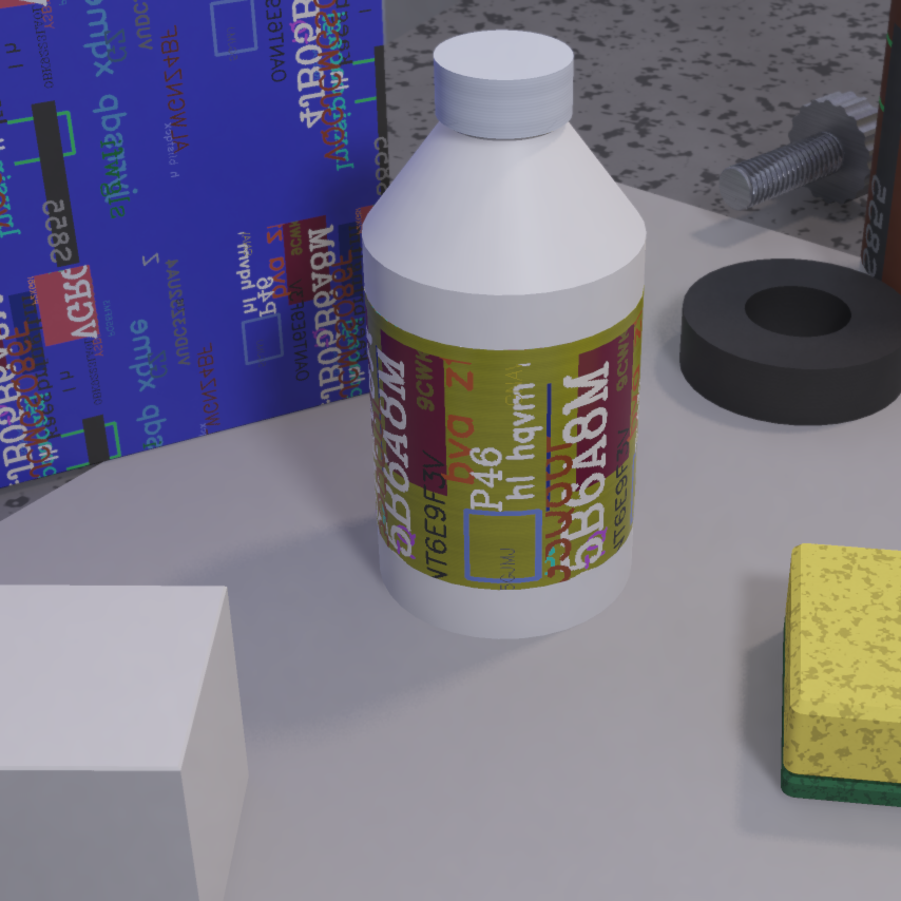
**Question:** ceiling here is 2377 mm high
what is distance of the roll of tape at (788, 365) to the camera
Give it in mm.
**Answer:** Around 494 mm

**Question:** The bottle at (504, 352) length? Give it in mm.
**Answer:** Around 142 mm

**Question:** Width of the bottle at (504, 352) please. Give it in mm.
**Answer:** Around 62 mm

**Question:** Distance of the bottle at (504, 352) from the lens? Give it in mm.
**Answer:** Around 376 mm

